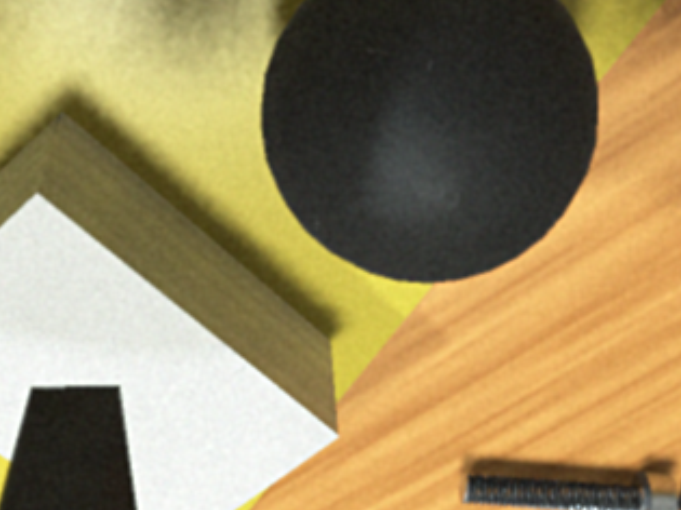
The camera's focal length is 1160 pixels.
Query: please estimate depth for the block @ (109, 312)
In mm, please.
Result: Somewhere near 161 millimeters.
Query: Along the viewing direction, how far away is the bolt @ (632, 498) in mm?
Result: It's 214 millimeters away.
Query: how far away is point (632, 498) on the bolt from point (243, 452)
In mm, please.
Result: That's roughly 80 millimeters.
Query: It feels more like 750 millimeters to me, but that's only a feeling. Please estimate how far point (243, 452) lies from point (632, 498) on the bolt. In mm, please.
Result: Roughly 80 millimeters in a straight line.
